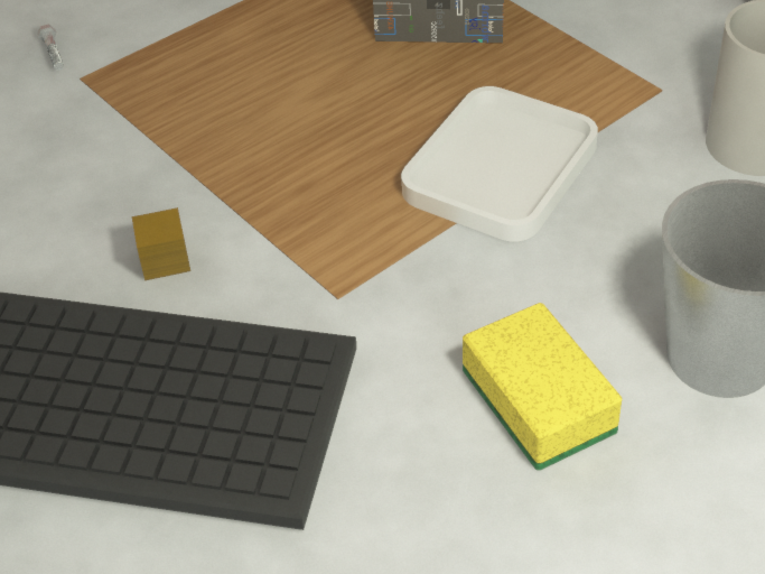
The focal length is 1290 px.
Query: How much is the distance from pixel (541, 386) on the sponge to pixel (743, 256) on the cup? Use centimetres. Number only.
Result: 14.9
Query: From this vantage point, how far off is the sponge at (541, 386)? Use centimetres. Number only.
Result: 72.2
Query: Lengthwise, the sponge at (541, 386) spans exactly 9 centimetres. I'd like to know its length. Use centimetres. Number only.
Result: 9
